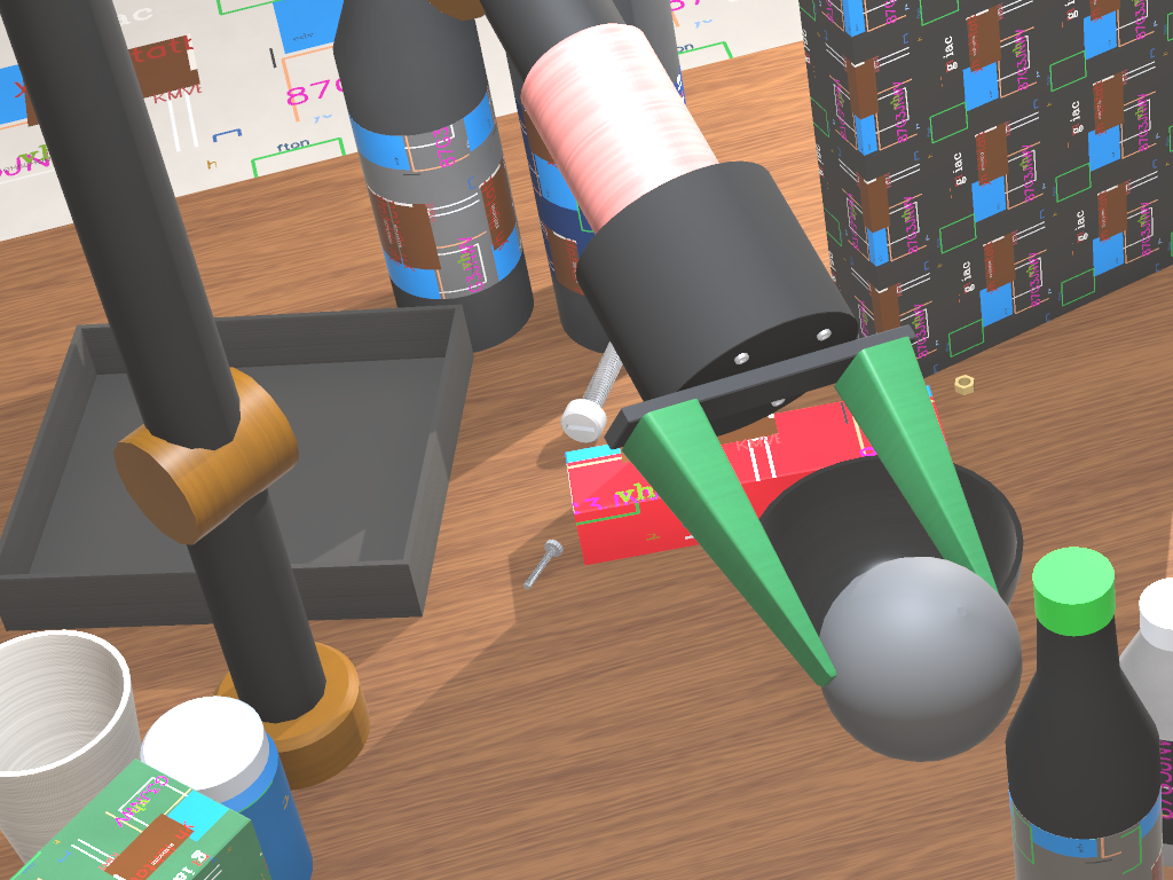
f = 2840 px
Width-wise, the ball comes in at 60 mm.
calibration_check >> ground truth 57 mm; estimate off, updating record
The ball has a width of 57 mm.
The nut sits 1407 mm from the camera.
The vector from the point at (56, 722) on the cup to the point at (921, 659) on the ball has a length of 543 mm.
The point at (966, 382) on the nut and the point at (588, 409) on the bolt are 188 mm apart.
